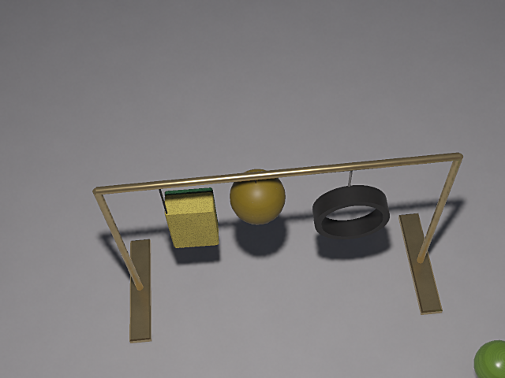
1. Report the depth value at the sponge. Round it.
approximately 84 centimetres
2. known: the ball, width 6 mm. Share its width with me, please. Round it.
It looks closer to 6 centimetres, so I'd double-check that 6 mm.
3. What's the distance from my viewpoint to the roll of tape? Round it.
approximately 80 centimetres
